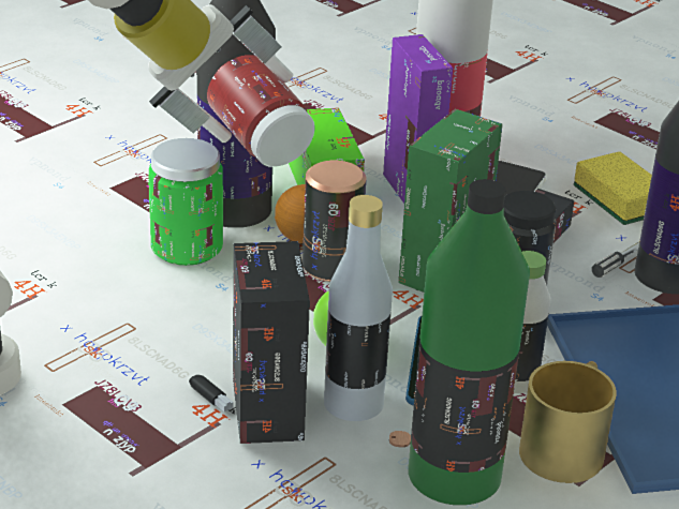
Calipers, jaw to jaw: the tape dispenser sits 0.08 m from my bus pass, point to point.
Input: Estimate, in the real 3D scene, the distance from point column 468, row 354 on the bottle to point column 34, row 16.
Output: 1.18 m
